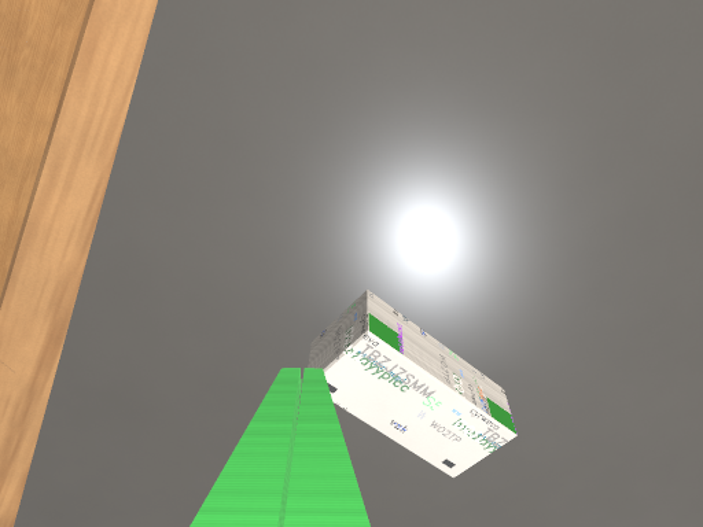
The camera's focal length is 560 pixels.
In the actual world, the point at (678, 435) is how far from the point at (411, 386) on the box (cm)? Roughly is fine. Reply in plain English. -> My estimate is 13 cm.
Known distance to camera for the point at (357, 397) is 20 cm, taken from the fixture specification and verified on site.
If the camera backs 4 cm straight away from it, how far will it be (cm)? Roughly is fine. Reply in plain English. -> It works out to 24 cm.
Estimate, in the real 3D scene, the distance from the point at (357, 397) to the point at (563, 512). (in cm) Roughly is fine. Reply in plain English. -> 14 cm
